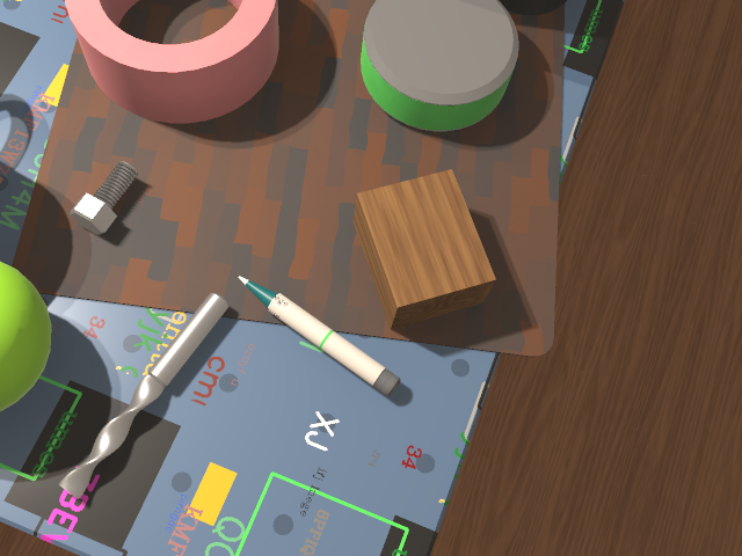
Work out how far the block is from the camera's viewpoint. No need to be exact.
43cm
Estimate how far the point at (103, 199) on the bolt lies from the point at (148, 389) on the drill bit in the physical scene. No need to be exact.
10cm
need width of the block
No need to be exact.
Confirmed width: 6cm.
6cm
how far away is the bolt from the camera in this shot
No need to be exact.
48cm
